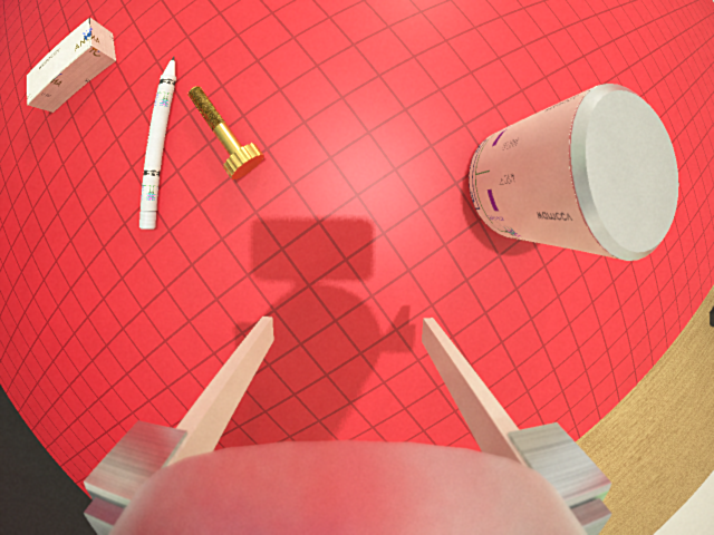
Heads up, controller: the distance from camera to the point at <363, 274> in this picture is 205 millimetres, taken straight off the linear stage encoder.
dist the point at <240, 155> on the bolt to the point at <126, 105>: 119 millimetres
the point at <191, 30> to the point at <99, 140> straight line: 107 millimetres
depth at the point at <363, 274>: 205 millimetres
